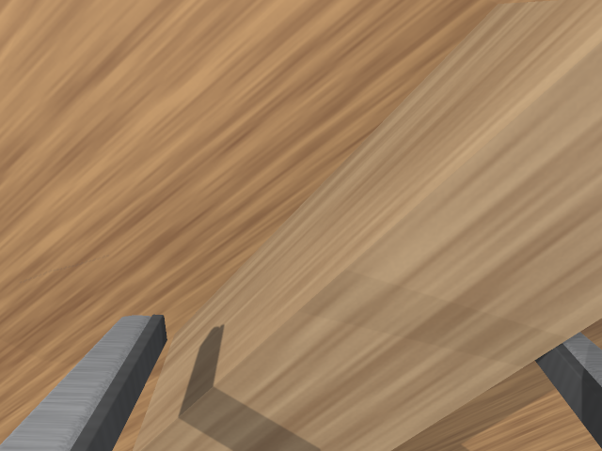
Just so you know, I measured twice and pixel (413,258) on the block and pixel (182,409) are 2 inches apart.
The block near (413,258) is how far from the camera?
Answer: 2.2 inches.
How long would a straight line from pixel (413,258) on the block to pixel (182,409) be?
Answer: 2 inches.
